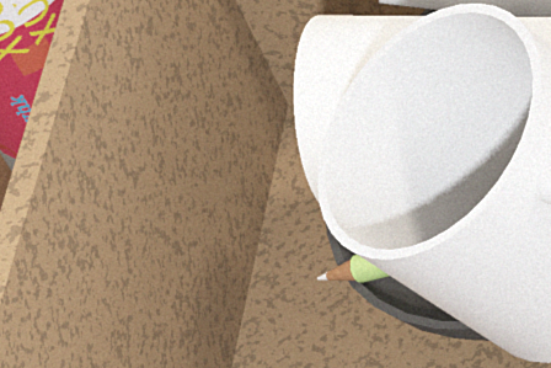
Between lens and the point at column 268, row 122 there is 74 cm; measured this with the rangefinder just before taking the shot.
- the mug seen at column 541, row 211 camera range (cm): 51.3
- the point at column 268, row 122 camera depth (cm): 74
